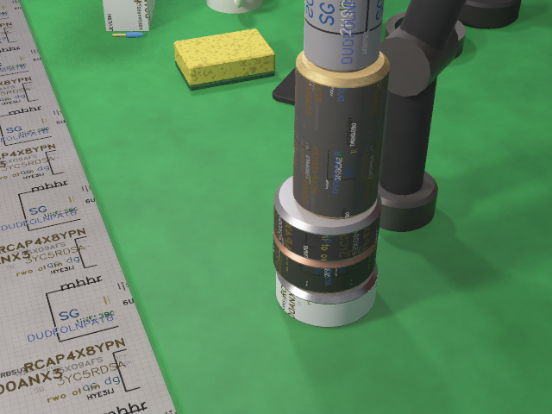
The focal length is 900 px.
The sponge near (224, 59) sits 1.03 meters from the camera.
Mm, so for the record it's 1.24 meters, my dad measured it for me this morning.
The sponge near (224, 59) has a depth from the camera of 1.24 meters.
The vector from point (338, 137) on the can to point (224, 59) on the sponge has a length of 0.52 meters.
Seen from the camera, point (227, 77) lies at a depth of 1.25 meters.
